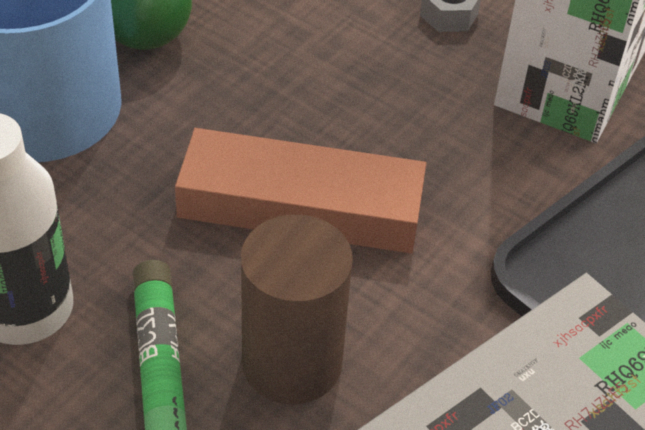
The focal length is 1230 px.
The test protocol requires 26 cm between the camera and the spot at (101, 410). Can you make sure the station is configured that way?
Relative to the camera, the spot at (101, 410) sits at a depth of 57 cm.
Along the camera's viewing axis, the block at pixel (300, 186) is 63.4 cm out.
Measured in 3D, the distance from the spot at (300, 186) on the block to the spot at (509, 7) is 22.4 cm.
